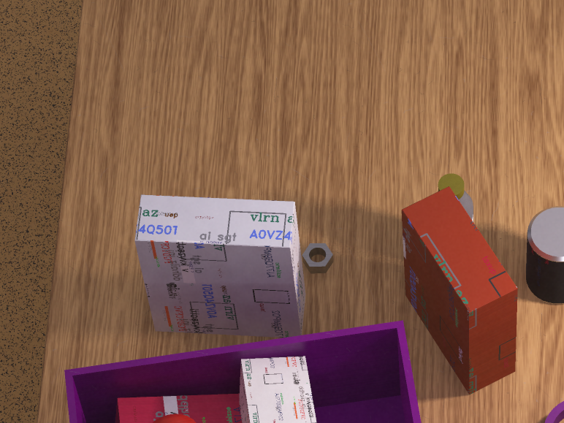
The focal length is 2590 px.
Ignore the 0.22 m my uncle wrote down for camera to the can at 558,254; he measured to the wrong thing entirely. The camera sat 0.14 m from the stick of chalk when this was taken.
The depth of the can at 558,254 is 2.97 m.
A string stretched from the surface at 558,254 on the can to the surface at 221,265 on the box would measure 0.39 m.
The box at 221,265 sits 2.92 m from the camera.
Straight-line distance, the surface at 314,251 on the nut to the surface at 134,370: 0.34 m.
